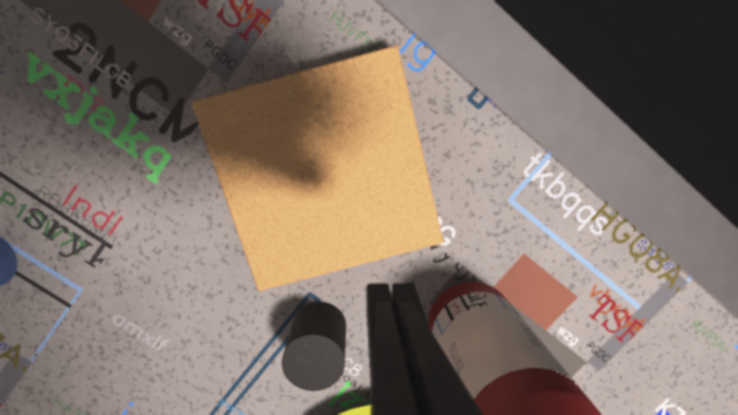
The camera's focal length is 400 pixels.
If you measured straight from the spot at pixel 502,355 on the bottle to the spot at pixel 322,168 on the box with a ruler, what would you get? 4.8 in.
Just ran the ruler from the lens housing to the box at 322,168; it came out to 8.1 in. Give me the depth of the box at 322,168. 8.1 in.
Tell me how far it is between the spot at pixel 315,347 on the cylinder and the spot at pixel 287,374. 0.8 in.
